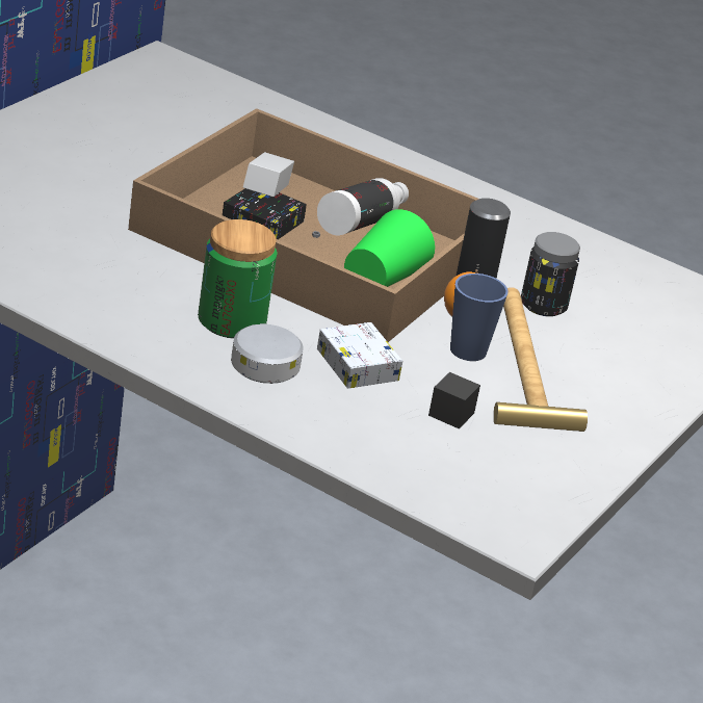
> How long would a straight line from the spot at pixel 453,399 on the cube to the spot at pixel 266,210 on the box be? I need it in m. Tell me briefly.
Just about 0.47 metres.
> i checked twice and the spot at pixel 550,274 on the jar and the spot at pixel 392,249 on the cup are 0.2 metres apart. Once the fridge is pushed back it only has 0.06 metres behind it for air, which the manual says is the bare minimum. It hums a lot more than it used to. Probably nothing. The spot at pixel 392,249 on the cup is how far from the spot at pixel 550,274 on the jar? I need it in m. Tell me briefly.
0.2 metres
